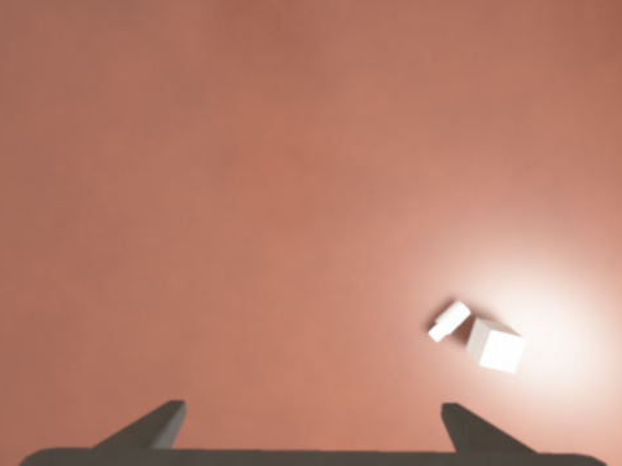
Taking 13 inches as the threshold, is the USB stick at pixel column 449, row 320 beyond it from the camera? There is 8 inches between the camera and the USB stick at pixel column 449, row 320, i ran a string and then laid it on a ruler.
Nope.
